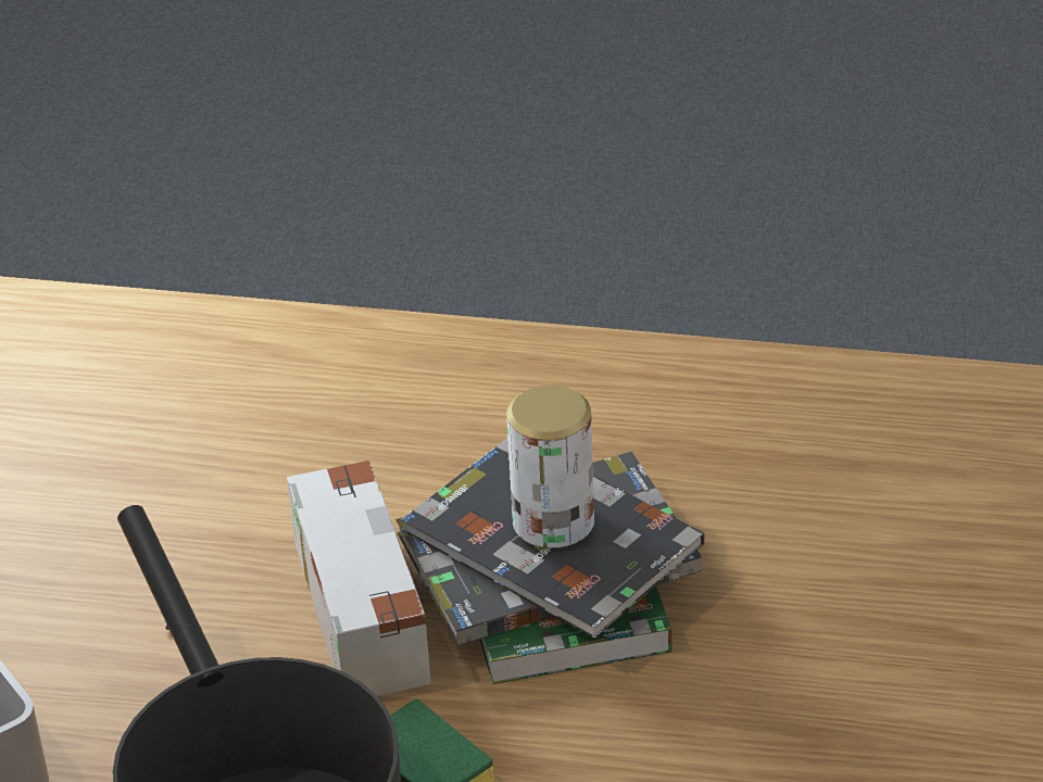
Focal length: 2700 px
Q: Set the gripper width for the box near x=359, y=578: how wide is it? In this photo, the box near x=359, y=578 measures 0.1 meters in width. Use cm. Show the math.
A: True span ≈ 10.0 cm (given)
So the width is 10.0 cm.
